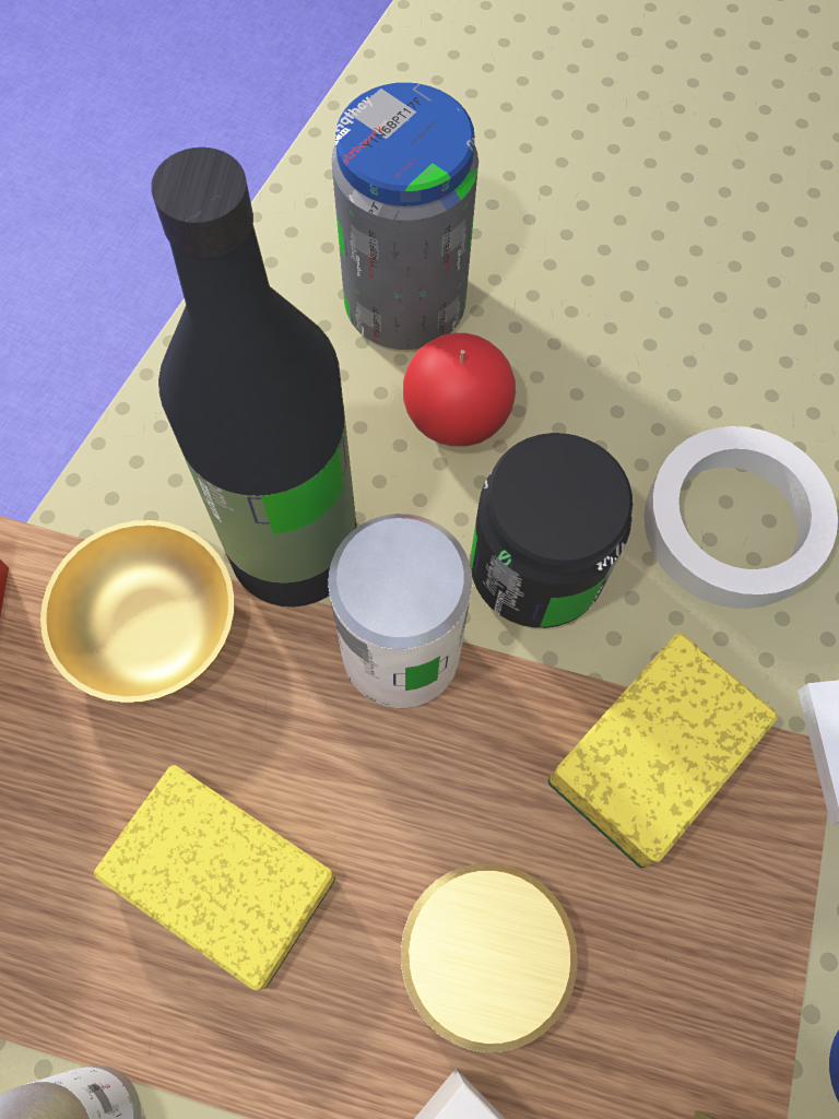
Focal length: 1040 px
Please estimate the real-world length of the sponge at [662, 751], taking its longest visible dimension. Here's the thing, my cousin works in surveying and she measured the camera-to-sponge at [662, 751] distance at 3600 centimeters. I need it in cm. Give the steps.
3600 centimeters can't be right, so I'll go by the picture.
Depth ≈ 54.0 cm
Edge pixels: (597, 828), (727, 671)
Apparent size = sqrt((727 - 597)^2 + (828 - 671)^2) = 204 px
Physical size = depth * apparent size / focal length = 54.0 * 204 / 1040 = 10.6 cm
